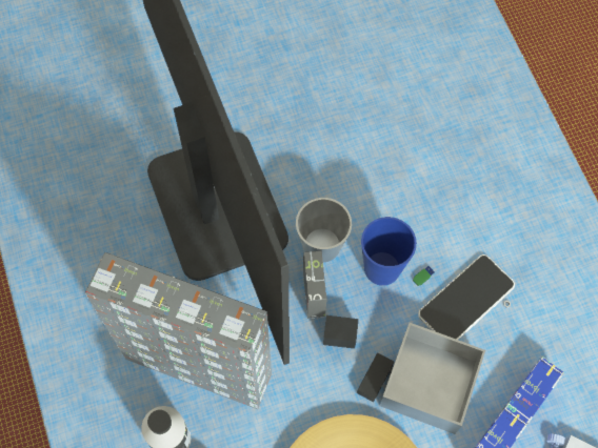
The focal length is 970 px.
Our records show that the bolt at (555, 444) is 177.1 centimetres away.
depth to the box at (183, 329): 146.3 centimetres
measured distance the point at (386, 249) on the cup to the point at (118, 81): 68.3 centimetres
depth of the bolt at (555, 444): 177.1 centimetres
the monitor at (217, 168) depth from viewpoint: 162.7 centimetres
